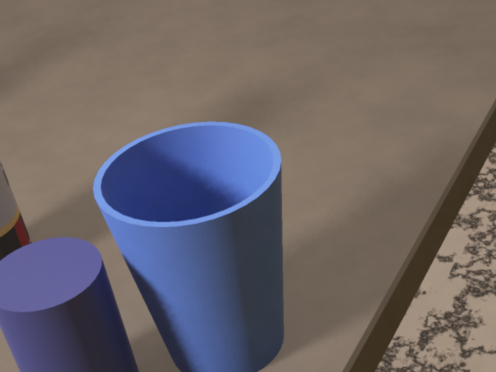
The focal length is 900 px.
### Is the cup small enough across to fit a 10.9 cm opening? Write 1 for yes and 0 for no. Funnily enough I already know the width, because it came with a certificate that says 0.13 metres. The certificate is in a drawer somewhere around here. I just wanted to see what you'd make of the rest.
0.

